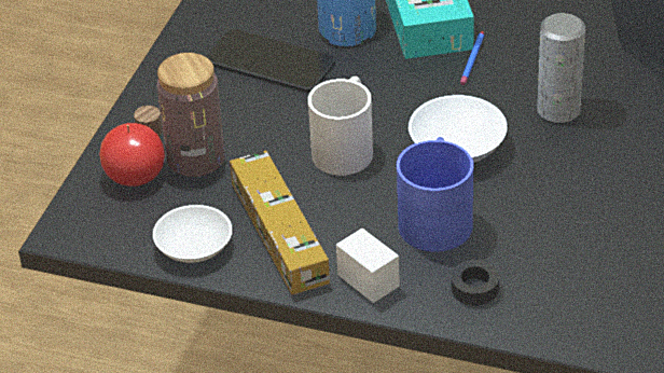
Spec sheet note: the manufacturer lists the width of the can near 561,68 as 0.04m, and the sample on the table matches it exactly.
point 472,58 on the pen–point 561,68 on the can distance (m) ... 0.14
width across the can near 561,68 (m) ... 0.04
